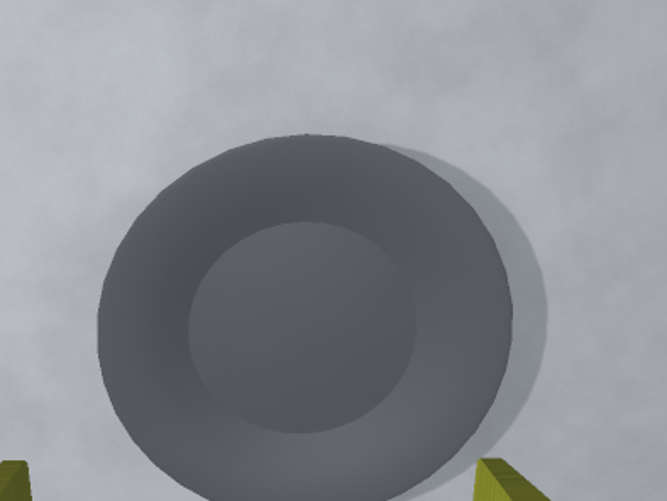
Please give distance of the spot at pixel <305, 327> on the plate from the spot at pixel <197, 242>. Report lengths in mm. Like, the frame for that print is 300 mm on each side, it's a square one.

The spot at pixel <305, 327> on the plate and the spot at pixel <197, 242> are 79 mm apart.

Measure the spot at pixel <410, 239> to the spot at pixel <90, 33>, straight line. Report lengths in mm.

The direct distance between the spot at pixel <410, 239> and the spot at pixel <90, 33> works out to 197 mm.

